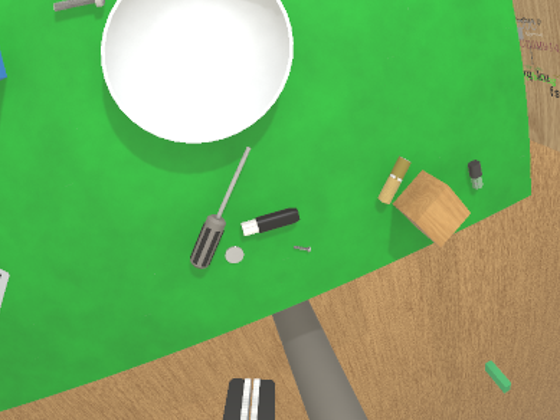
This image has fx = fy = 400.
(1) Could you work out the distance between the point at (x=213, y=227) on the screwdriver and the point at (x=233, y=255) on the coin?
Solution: 48 millimeters
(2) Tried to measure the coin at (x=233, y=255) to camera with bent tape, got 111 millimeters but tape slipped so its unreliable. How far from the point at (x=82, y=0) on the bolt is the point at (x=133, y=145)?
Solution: 138 millimeters
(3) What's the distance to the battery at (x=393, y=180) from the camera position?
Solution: 395 millimeters
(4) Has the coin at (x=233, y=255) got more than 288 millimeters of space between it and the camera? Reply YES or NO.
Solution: YES
